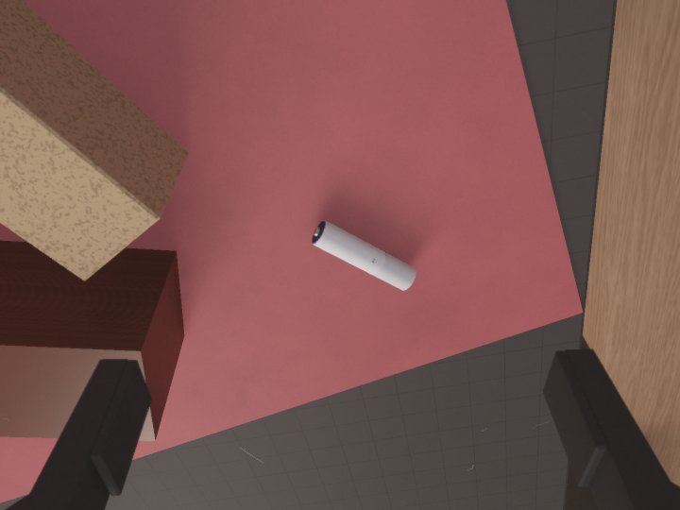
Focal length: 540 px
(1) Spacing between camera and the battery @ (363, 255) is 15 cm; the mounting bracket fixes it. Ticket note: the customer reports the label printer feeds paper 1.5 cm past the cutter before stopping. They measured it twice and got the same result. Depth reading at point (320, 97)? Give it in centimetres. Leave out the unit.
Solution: 13
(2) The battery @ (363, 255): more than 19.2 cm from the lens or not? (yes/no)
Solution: no
